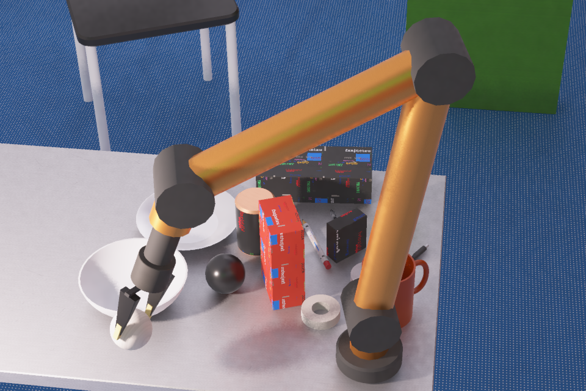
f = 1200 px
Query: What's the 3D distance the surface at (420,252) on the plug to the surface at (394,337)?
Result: Around 32 cm.
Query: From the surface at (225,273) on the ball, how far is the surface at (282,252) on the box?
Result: Around 13 cm.
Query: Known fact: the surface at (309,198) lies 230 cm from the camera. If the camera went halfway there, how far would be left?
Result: 115 cm.
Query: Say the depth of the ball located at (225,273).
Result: Around 207 cm.
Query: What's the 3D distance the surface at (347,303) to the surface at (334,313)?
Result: Around 14 cm.
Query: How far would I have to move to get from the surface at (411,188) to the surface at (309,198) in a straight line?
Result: Around 59 cm.
